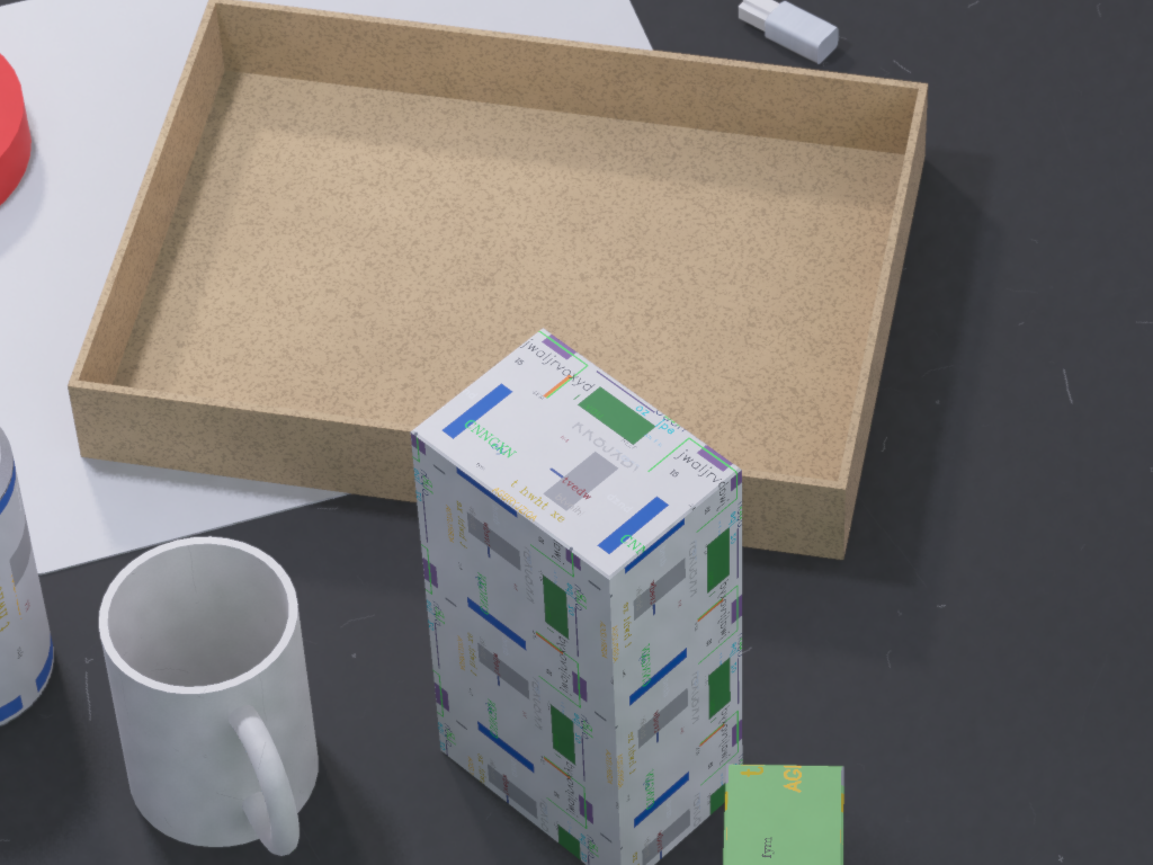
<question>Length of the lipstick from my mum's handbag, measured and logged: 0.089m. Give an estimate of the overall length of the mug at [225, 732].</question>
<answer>~0.11m.</answer>
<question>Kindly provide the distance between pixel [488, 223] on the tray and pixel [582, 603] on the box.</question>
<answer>~0.35m.</answer>
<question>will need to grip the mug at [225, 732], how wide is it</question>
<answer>~0.07m.</answer>
